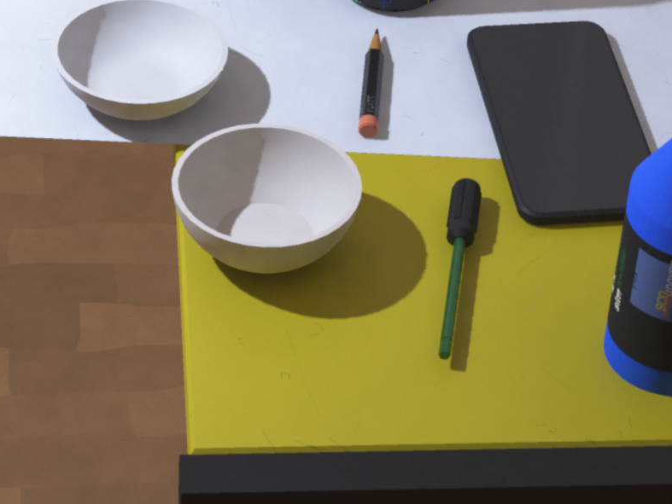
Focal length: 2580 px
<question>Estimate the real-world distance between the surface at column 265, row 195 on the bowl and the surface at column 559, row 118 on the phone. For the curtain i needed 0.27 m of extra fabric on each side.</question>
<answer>about 0.16 m</answer>
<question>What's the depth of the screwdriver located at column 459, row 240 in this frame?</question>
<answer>about 1.24 m</answer>
